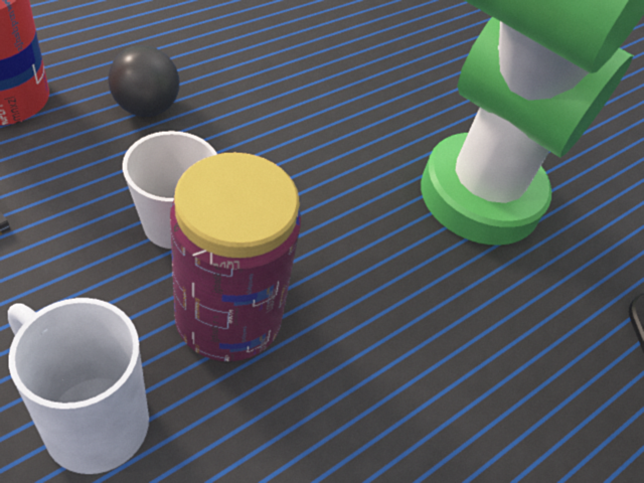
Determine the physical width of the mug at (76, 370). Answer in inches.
Roughly 2.7 in
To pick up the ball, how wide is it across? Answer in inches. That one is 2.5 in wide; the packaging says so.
2.5 in
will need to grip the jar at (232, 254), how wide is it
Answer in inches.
Roughly 3.1 in
